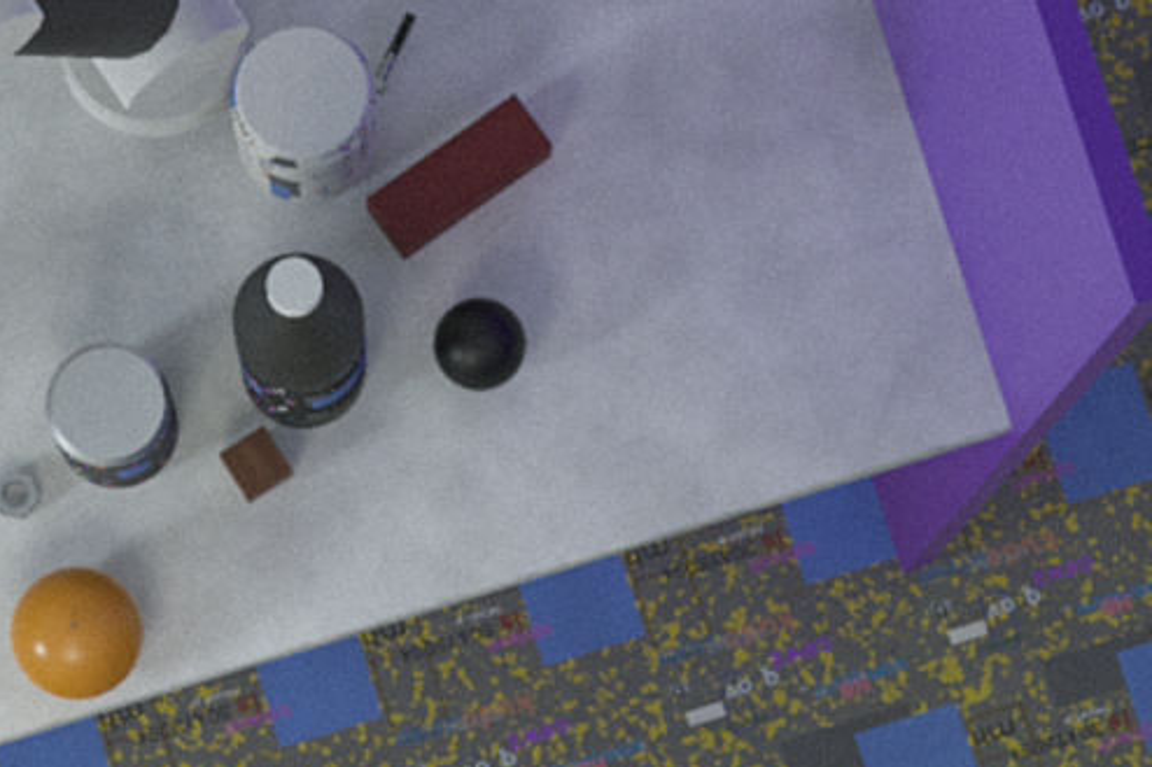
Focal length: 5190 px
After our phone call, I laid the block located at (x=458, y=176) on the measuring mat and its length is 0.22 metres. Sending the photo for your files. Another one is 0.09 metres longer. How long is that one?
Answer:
0.31 metres.
